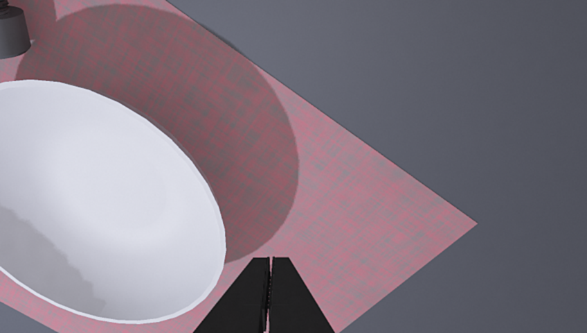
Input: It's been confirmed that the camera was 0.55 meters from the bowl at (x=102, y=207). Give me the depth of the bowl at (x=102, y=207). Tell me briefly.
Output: The answer is 0.55 meters.
